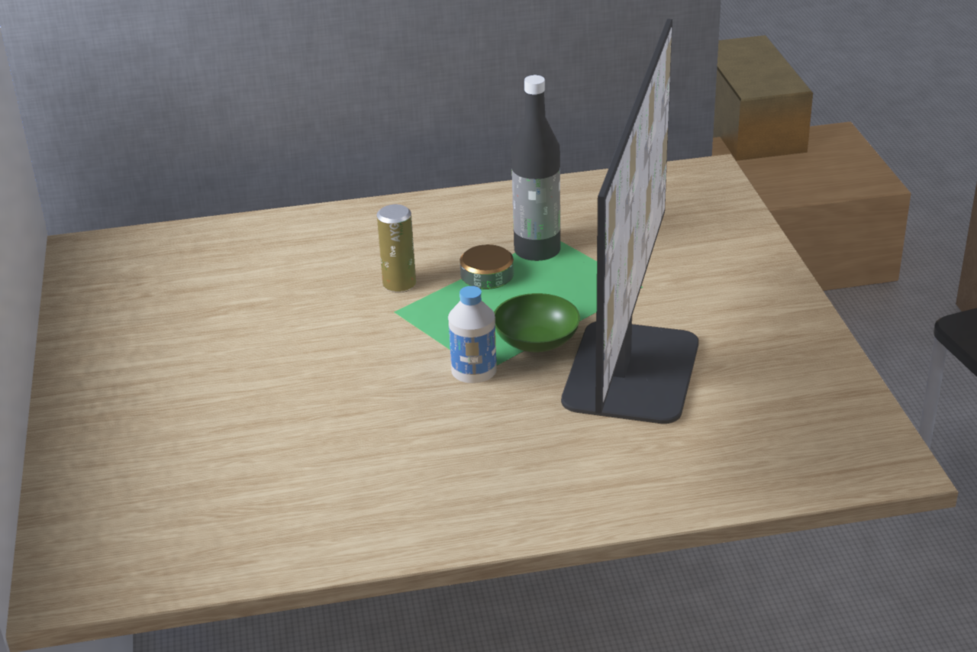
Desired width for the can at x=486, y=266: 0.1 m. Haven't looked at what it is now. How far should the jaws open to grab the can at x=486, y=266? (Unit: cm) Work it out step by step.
Distance from the camera: about 237.5 cm
Edges: (460, 266), (513, 266)
Size in the image = 513 - 460 = 53 px
Focal length: about 1520 px
Physical size = distance from the camera * size in the image / focal length = 237.5 * 53 / 1520 = 8.3 cm
